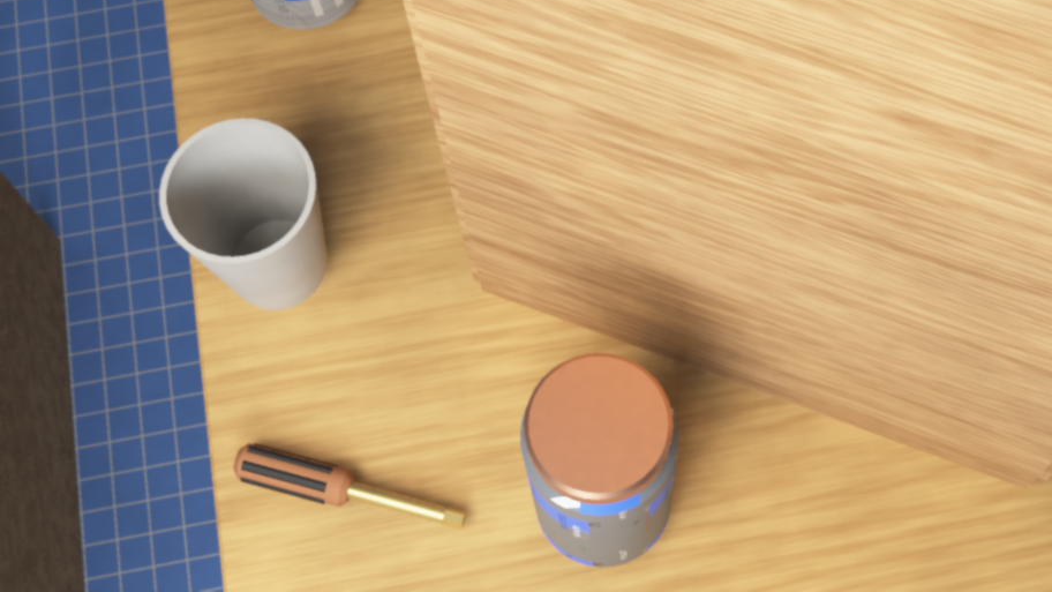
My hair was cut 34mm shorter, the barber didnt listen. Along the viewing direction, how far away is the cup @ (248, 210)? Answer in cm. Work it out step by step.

Real size ≈ 7.1 cm
Opposite edges: (207, 266), (305, 151)
Apparent size = √((305 − 207)² + (266 − 151)²) = 151 px
Focal length ≈ 1720 px
Depth = focal length × real size / apparent size = 1720 × 7.1 / 151 = 80.9 cm
